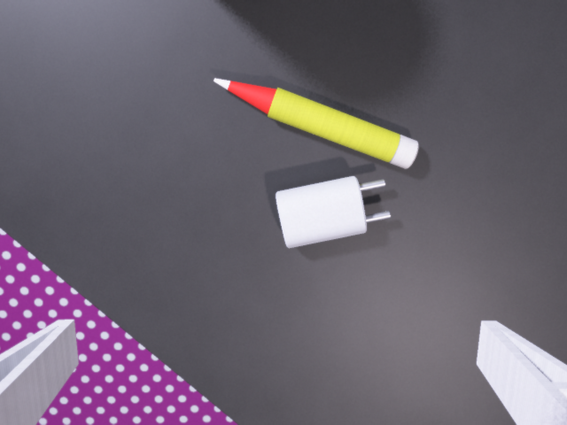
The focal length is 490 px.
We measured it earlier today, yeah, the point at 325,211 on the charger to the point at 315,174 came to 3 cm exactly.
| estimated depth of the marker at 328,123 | 26.7 cm. |
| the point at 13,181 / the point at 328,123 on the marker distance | 18.7 cm. |
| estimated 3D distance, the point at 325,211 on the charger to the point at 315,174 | 3 cm. |
